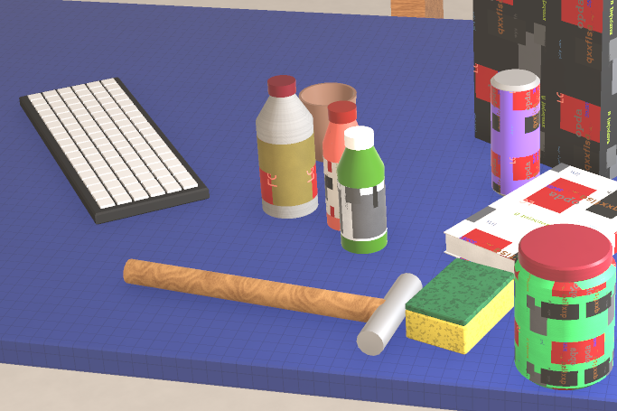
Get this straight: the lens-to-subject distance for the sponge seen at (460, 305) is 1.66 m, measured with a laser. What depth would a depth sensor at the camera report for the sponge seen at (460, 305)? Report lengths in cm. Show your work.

Depth = 166.0 cm (from the question)
There's nothing to calculate: the depth is 166.0 cm.
